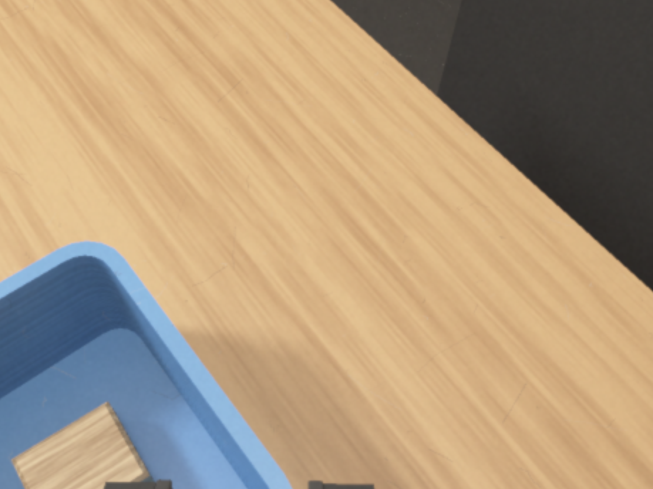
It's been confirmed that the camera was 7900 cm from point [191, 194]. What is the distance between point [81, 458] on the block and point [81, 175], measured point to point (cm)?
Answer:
11.2 cm
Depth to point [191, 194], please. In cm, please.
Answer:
It looks closer to 25.4 cm, so I'd double-check that 7900 cm.
